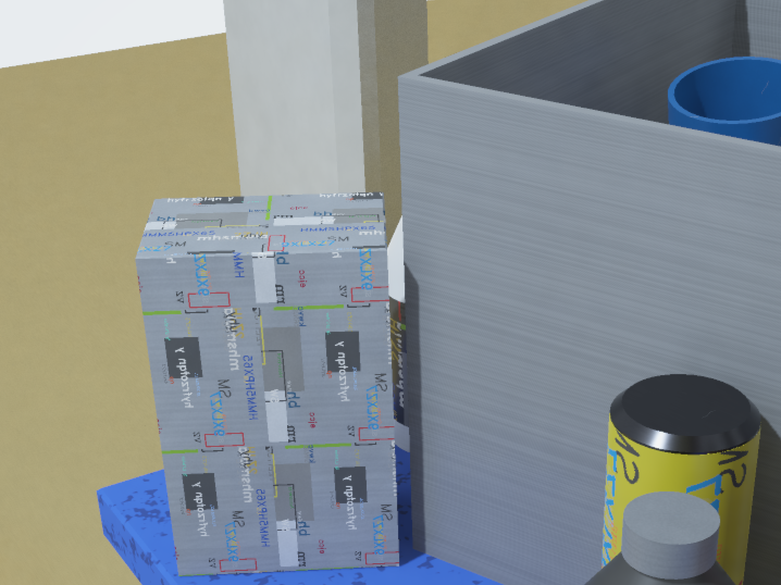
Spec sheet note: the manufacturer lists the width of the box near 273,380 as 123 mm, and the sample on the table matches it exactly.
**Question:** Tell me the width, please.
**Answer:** 123 mm

